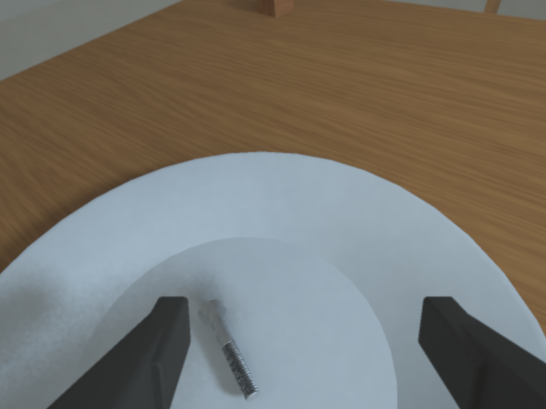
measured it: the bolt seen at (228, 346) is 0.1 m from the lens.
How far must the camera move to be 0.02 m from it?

0.08 m

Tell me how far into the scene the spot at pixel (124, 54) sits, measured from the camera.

About 0.269 m

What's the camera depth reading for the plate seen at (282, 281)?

About 0.12 m

